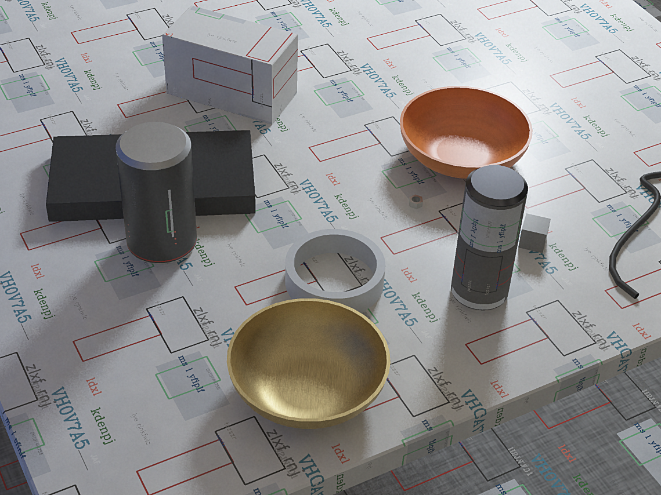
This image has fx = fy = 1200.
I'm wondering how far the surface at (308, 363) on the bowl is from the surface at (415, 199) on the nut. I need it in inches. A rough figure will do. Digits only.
10
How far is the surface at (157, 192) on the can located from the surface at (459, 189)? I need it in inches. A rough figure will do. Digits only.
13
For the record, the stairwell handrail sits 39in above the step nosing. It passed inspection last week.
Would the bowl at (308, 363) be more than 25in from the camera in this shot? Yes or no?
Yes
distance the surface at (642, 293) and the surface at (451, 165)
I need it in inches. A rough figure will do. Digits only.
9
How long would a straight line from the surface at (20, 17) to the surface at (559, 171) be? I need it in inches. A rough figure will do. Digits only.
26
